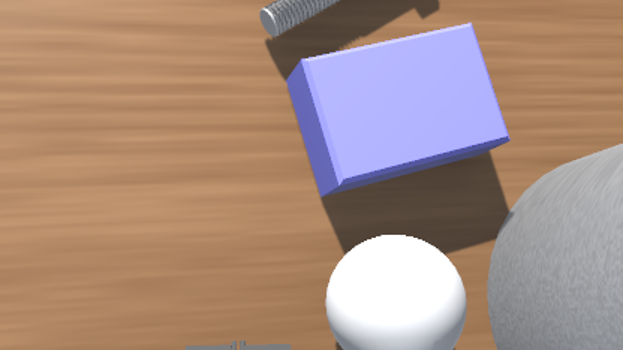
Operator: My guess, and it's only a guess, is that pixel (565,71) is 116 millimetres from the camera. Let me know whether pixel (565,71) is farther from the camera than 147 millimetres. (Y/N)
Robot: Y.
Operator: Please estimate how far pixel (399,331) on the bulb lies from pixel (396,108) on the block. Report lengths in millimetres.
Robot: 53 millimetres.
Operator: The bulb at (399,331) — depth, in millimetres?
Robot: 151 millimetres.
